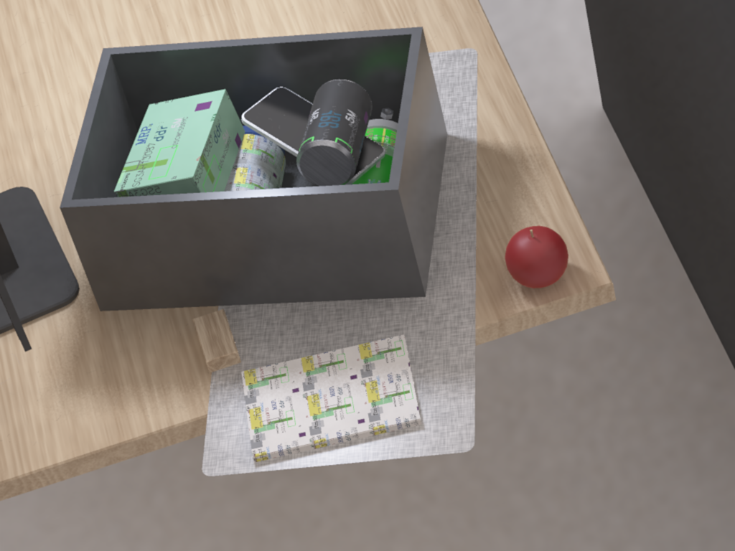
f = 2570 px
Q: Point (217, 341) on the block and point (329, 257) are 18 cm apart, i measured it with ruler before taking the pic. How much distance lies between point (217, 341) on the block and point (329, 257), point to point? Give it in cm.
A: 18 centimeters
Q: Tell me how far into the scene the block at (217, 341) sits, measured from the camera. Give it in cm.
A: 329 centimeters
